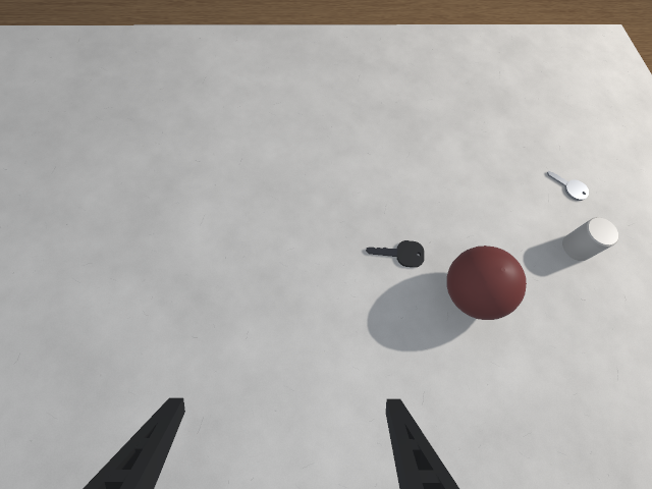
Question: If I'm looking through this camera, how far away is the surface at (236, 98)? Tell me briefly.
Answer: Roughly 452 mm.

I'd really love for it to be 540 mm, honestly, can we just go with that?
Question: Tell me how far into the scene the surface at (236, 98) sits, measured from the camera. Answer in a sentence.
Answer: That's 452 mm.

